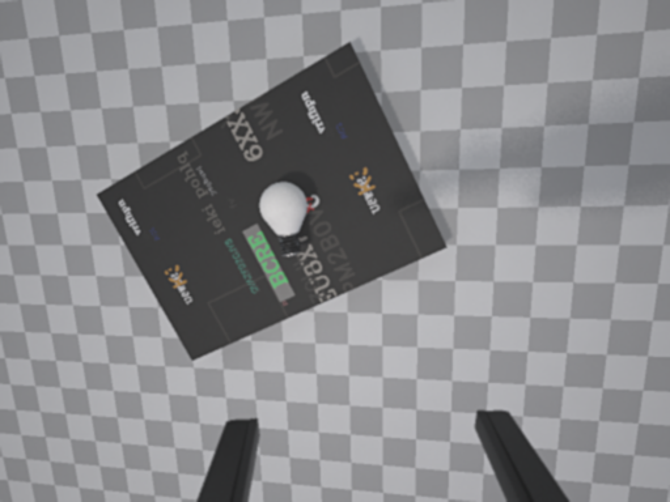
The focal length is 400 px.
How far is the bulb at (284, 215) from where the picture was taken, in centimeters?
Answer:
20.9 cm
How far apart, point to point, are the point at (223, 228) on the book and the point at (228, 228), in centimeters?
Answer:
0.3 cm
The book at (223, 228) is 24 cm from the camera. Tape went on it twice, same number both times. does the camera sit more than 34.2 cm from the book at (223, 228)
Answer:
no
